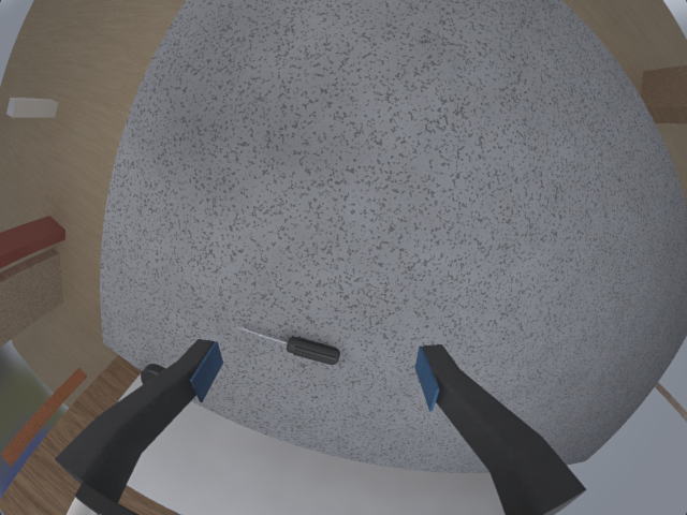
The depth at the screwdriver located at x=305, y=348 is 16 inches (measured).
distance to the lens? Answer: 16 inches
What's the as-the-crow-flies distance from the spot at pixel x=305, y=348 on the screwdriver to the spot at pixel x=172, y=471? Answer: 28.9 inches
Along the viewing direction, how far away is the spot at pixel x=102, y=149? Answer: 55.9 inches
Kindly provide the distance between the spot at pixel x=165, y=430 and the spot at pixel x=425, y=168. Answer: 42.3 inches
